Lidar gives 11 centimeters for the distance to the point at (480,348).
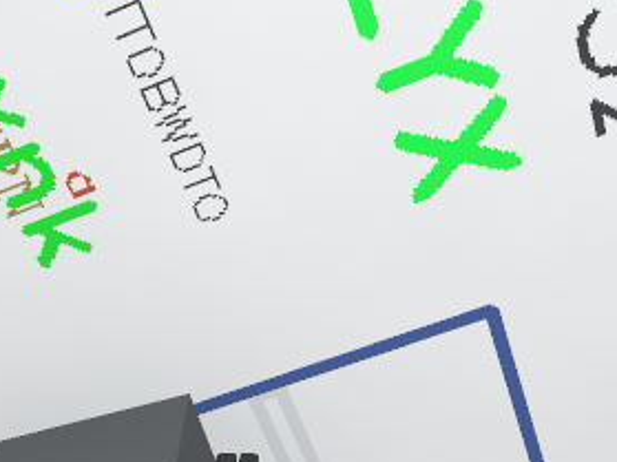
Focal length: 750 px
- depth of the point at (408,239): 10.4 centimeters
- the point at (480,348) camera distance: 11 centimeters
